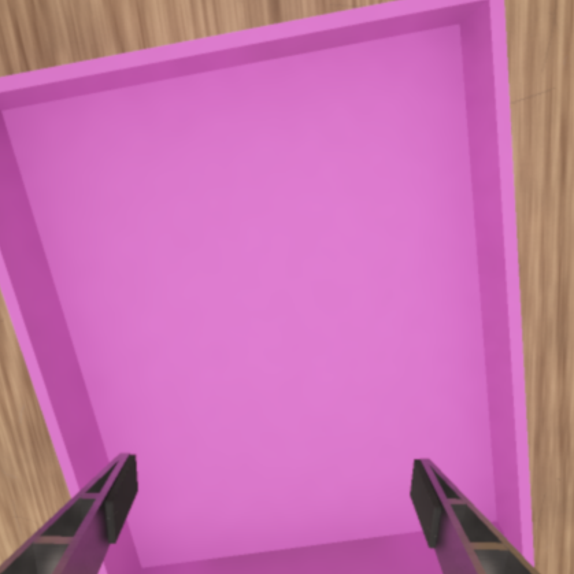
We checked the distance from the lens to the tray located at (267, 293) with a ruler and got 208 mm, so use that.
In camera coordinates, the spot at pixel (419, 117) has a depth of 185 mm.
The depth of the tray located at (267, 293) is 208 mm.
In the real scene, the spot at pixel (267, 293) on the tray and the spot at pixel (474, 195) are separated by 102 mm, point to point.
